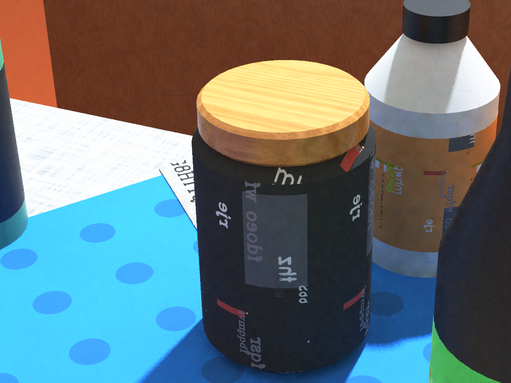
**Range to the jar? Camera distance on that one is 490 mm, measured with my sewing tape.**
Seen from the camera, the jar lies at a depth of 490 mm.

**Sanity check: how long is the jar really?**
Along its longest axis, the jar measures 151 mm.

